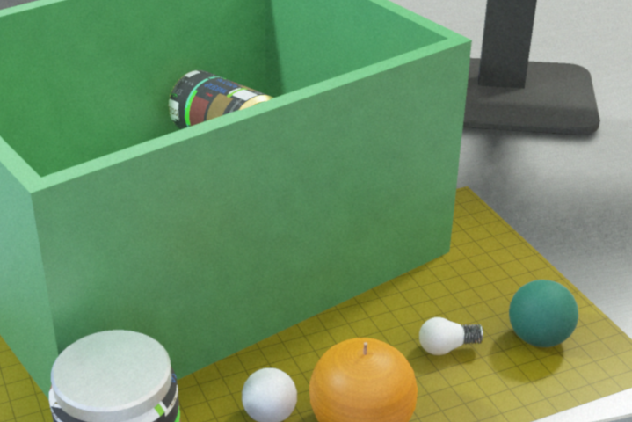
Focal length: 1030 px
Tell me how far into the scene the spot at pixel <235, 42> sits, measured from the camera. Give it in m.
1.091
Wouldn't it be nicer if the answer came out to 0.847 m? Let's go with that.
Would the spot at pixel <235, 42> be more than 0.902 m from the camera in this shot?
Yep
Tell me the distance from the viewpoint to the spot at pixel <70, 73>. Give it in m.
0.985
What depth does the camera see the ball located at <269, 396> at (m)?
0.781
